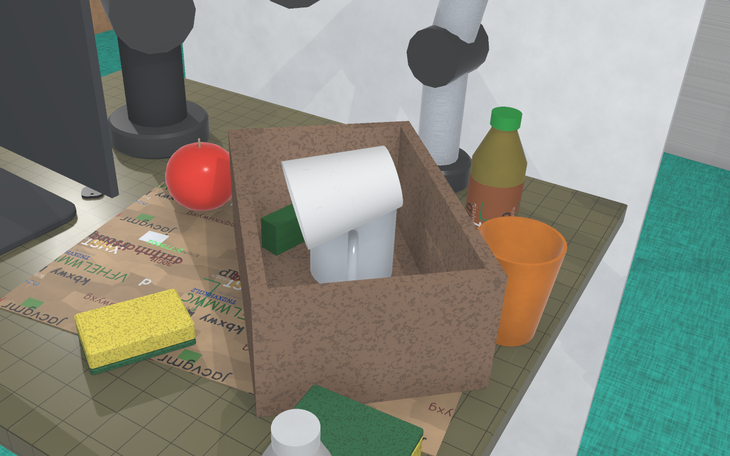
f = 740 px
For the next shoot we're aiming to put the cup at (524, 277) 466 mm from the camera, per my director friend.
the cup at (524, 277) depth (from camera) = 635 mm
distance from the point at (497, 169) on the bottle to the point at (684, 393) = 1234 mm
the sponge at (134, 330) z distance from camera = 648 mm
